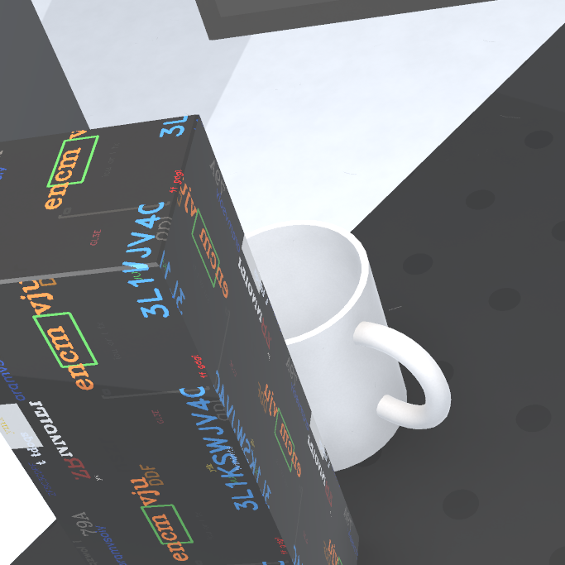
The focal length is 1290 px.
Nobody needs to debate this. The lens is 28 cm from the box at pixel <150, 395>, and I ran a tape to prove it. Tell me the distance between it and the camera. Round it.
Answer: 28 cm
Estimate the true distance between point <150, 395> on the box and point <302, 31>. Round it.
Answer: about 157 cm
